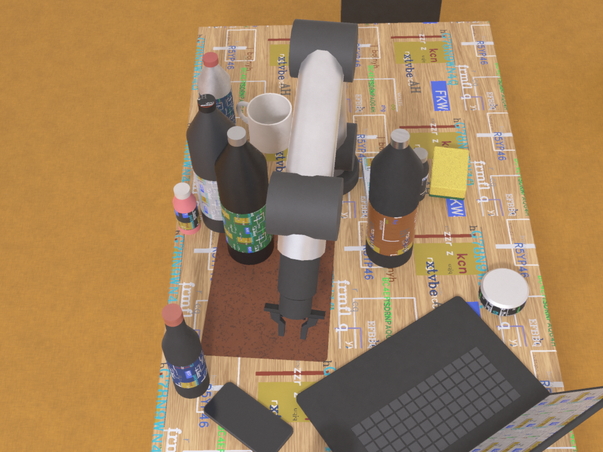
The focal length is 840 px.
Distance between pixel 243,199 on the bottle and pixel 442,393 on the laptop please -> 0.46 m
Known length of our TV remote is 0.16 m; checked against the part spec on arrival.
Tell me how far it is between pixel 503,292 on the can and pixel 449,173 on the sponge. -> 0.28 m
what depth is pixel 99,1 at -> 3.09 m
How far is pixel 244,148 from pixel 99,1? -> 1.99 m
